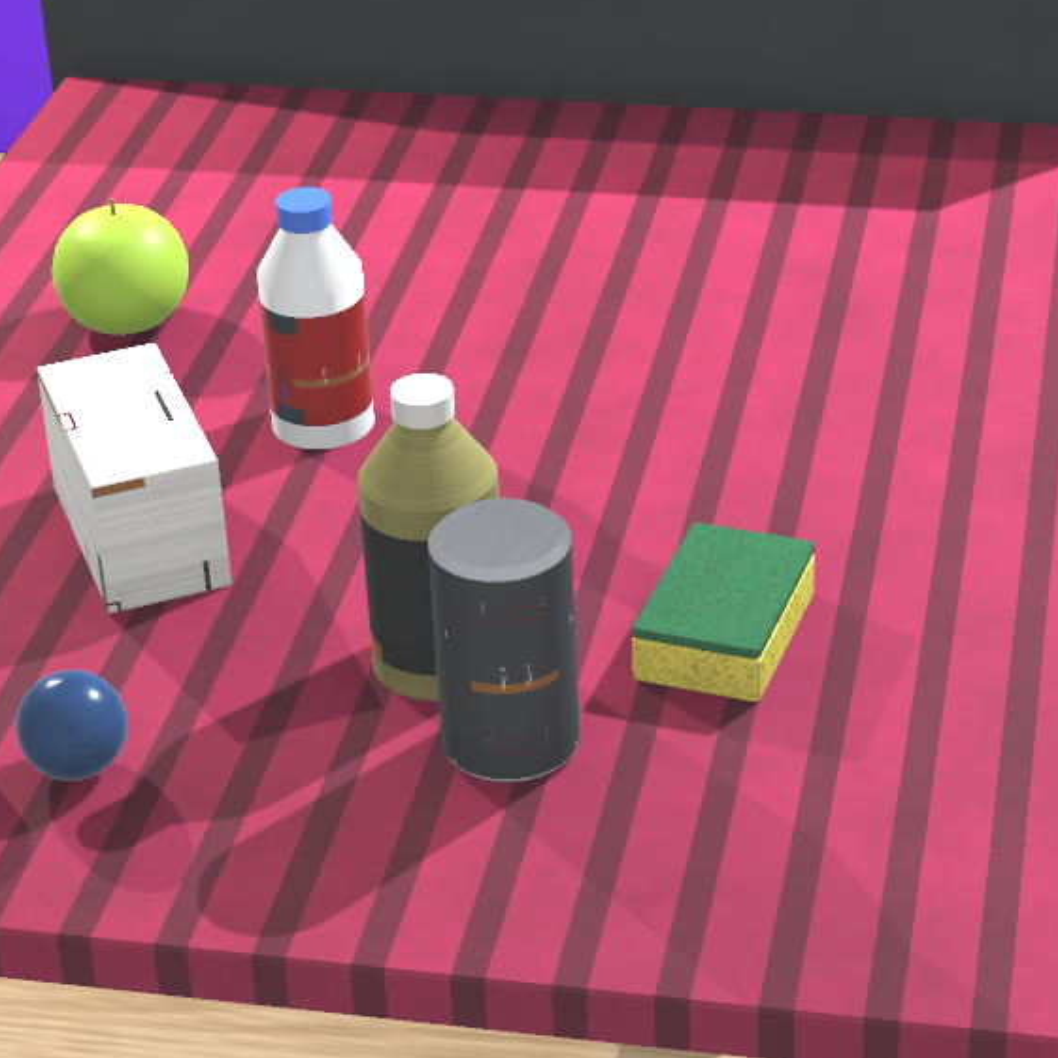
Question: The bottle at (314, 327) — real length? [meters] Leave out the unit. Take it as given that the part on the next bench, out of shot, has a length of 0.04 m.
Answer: 0.15

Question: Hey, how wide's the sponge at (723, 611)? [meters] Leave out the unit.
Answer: 0.07

